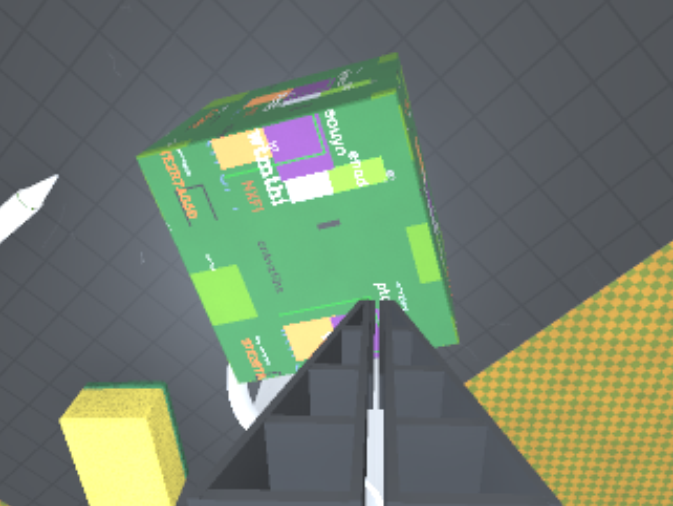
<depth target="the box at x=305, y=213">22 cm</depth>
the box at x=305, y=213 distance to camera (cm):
22
